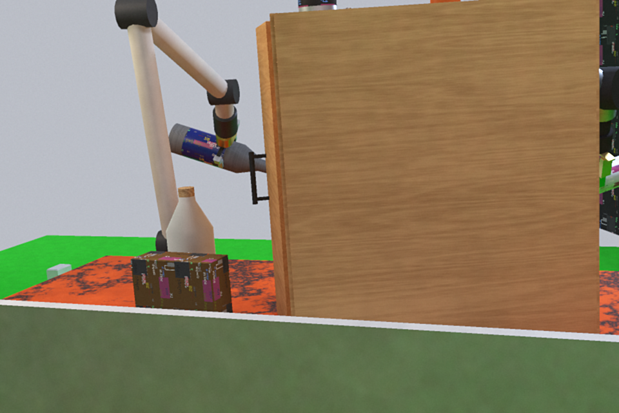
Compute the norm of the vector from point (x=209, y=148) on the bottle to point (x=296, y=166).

0.813 metres.

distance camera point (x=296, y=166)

1.223 metres.

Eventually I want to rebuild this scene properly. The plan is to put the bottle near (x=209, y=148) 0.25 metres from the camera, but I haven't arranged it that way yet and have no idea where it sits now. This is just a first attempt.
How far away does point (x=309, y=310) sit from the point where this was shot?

1.264 metres.

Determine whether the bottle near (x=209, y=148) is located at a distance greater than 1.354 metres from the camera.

Yes.

